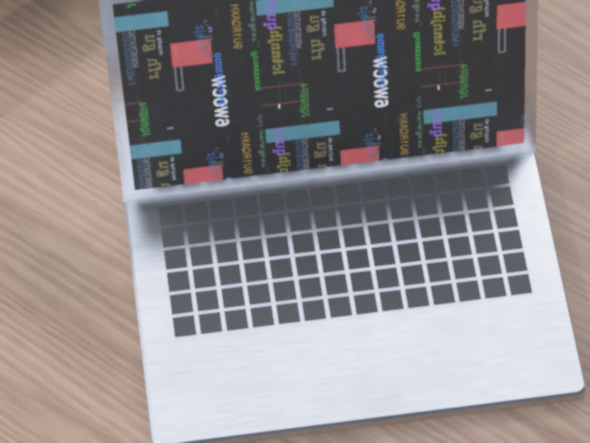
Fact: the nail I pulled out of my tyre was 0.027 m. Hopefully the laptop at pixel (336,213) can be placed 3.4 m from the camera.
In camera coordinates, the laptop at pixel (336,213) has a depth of 1.9 m.
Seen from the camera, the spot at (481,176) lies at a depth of 1.9 m.
